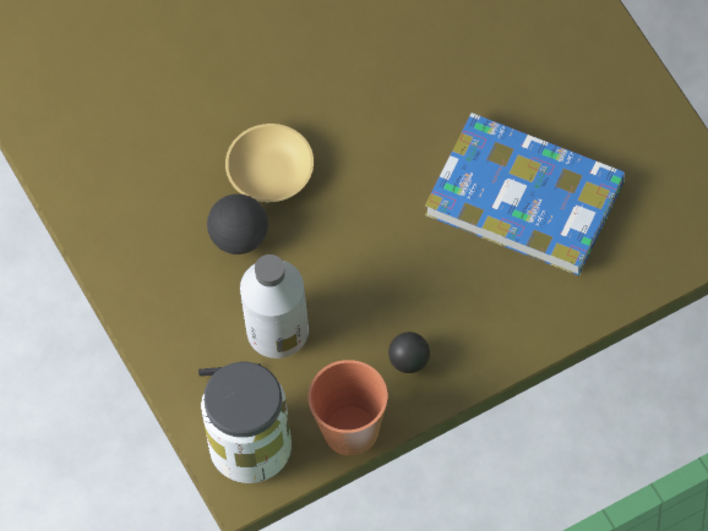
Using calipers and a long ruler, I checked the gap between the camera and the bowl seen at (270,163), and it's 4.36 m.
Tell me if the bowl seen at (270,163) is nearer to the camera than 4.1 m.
no
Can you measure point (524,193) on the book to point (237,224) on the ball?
I get 0.34 m.
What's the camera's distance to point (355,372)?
It's 4.16 m away.
